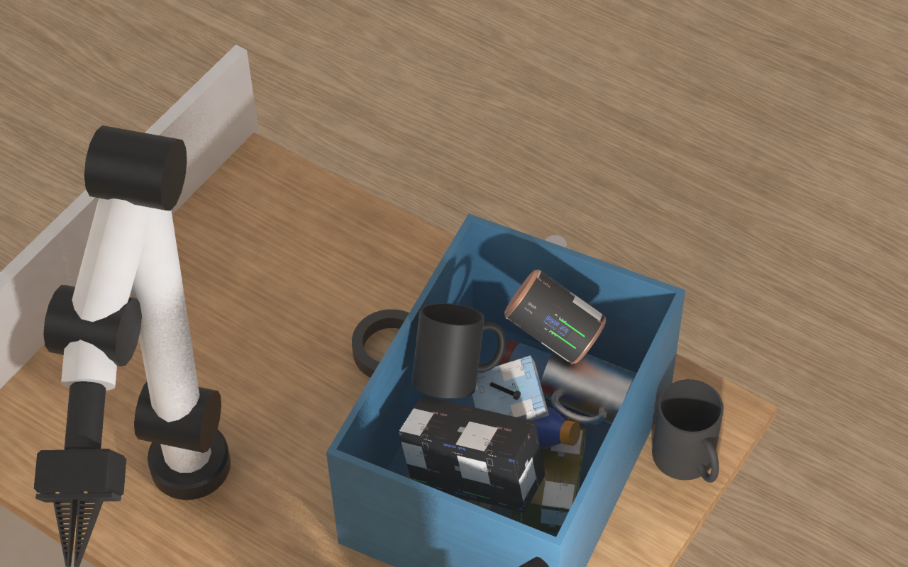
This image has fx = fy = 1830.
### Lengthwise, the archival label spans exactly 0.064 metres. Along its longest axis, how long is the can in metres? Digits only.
0.11

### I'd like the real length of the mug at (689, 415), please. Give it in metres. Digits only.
0.13

